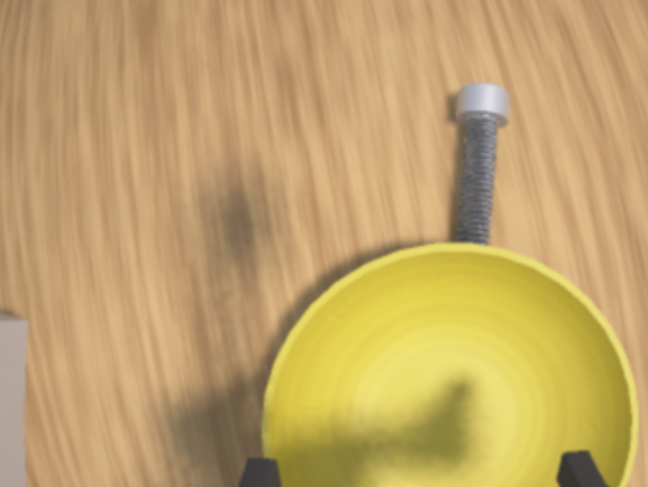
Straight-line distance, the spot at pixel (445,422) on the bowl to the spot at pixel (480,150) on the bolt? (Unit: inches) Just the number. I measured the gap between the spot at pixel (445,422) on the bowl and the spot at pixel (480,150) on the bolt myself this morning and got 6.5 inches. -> 6.5
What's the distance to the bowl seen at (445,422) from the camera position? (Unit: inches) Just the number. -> 11.1
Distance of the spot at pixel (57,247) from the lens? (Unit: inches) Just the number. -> 14.1
